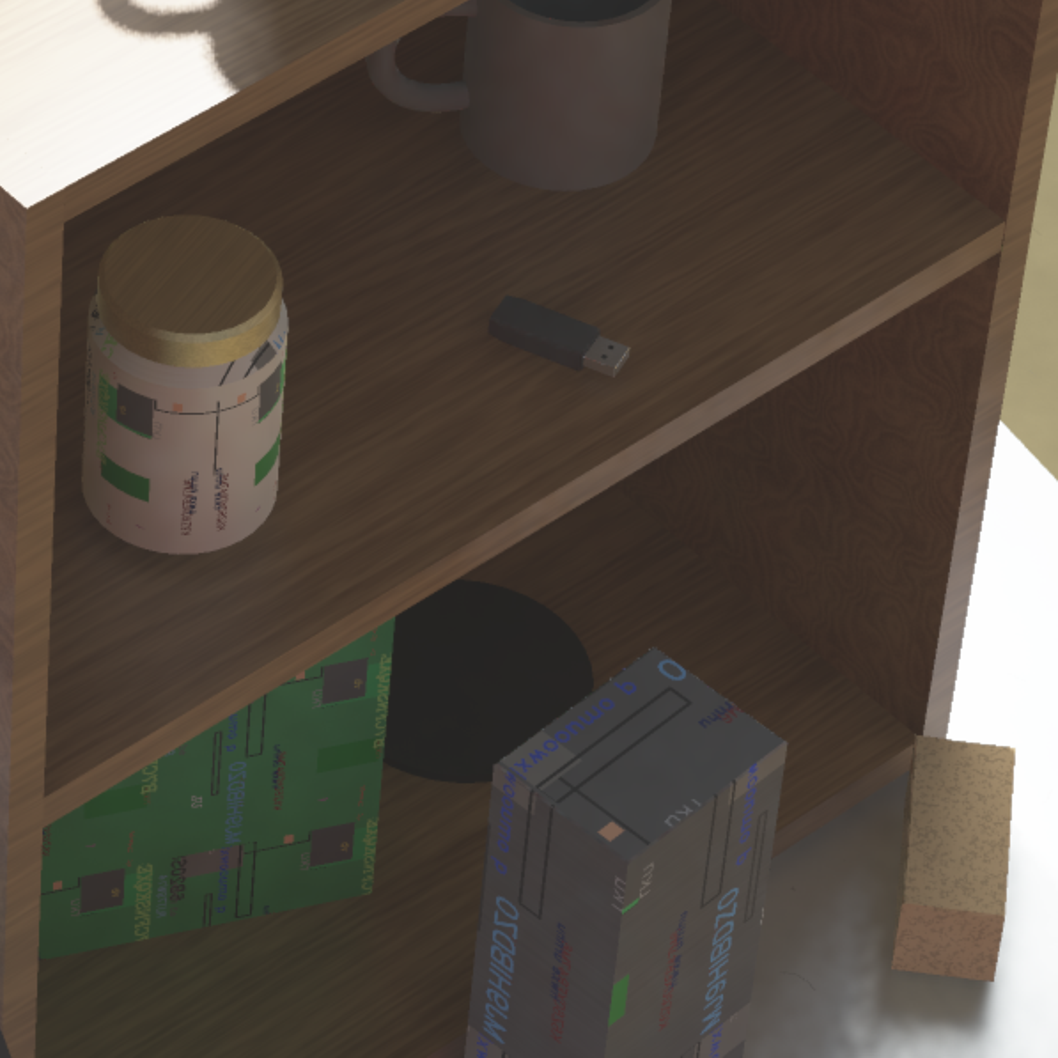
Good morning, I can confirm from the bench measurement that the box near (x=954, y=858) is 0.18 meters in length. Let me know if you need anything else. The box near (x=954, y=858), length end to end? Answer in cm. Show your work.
Real span ≈ 18.0 cm (your figure)
So the length is 18.0 cm.
